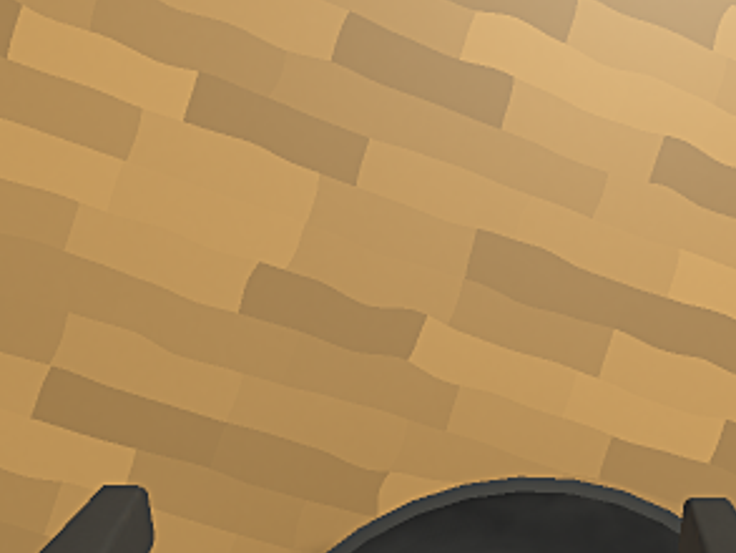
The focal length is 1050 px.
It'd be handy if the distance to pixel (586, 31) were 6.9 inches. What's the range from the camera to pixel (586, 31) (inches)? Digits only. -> 9.5
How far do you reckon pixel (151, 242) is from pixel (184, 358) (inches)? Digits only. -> 1
